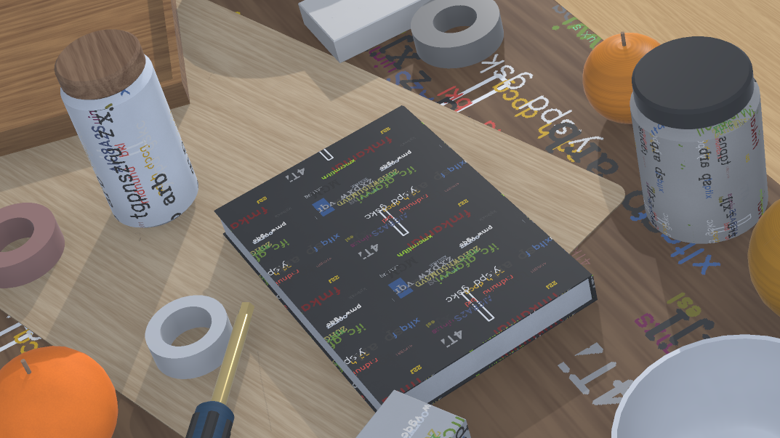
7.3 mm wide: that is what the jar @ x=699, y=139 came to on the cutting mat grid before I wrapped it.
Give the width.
I think there's been a mix-up: it looks like 7.3 cm, not 7.3 mm.
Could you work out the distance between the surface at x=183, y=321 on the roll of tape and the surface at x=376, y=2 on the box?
~30.6 cm.
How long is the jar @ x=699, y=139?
~12.3 cm.
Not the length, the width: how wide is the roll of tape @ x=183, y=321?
~4.9 cm.
